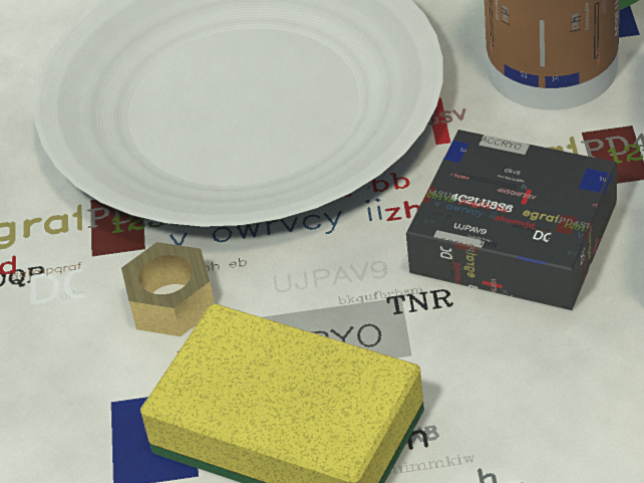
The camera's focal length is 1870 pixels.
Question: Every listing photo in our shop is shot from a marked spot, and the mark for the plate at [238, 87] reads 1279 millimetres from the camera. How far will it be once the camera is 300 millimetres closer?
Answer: 979 millimetres

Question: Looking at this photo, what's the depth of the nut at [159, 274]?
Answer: 1157 millimetres

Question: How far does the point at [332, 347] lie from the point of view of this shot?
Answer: 1064 millimetres

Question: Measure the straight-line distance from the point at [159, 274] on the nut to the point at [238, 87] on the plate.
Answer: 180 millimetres

